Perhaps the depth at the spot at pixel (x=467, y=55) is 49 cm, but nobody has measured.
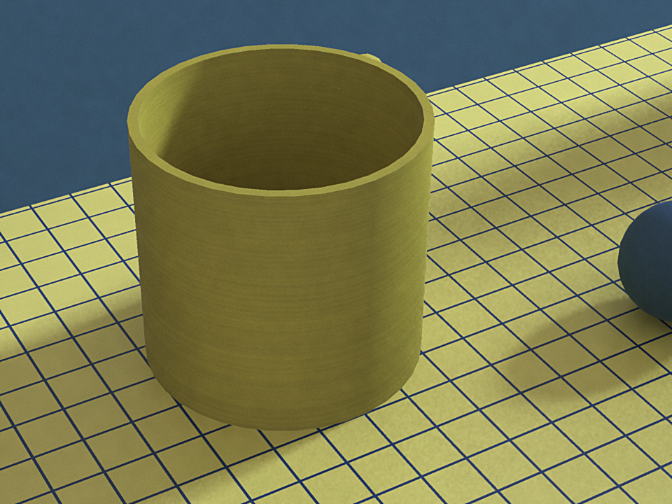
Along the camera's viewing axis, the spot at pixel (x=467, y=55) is 106.4 cm out.
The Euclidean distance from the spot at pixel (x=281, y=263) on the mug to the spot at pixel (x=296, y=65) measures 8.6 cm.
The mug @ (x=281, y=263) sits 38.9 cm from the camera.
